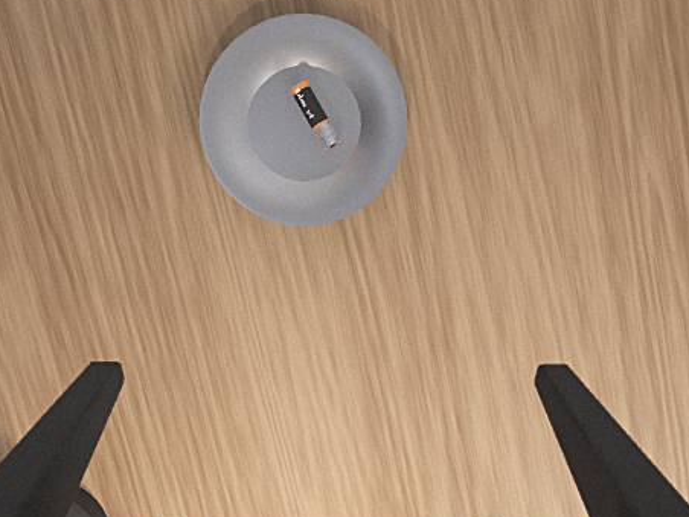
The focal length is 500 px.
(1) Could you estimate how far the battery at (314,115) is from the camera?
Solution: 362mm.
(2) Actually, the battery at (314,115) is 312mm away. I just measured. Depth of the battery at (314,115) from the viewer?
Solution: 312mm.
